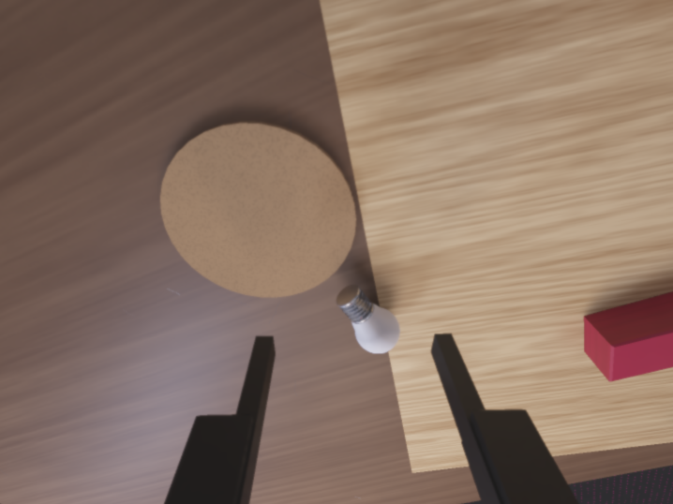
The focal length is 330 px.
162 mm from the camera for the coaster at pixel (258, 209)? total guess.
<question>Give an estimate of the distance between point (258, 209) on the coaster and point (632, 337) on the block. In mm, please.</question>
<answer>193 mm</answer>
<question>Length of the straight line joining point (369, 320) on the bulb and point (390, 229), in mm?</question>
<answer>45 mm</answer>
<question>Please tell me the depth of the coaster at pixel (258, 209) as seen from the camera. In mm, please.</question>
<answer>141 mm</answer>
